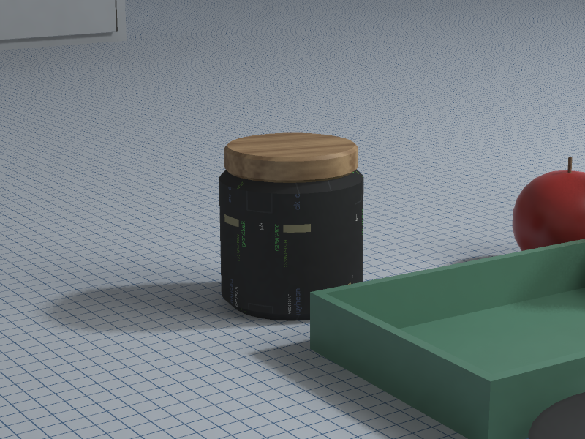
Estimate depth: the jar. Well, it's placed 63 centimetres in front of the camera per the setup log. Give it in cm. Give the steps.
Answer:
Distance from the camera ~ 63.0 cm (your figure)
There's nothing to calculate: the depth is 63.0 cm.
